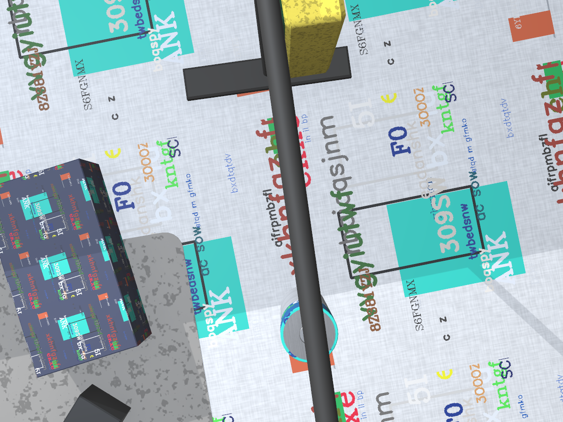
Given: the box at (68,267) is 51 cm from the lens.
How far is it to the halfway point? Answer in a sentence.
That comes to 25.5 cm.
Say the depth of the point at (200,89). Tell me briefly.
55.9 cm from the camera.
